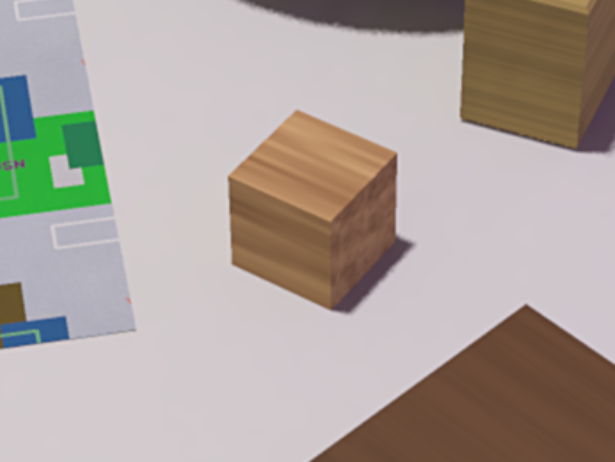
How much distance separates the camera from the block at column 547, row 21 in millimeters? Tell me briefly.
In camera coordinates, the block at column 547, row 21 has a depth of 516 millimetres.

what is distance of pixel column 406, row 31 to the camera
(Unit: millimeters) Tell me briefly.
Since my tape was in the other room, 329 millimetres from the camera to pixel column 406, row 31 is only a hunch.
Along the camera's viewing axis, pixel column 406, row 31 is 569 millimetres out.

